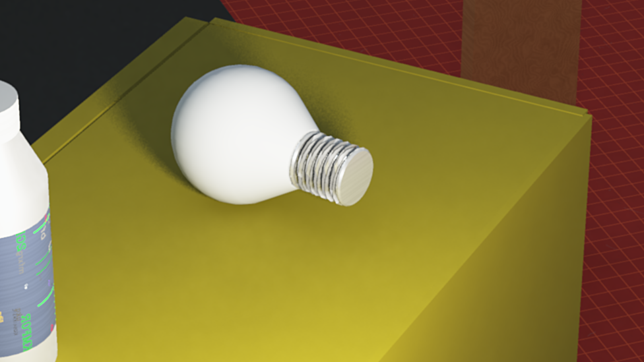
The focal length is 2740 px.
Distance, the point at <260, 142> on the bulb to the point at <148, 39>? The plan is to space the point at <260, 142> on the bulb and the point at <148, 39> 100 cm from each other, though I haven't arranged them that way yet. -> 119.8 cm.
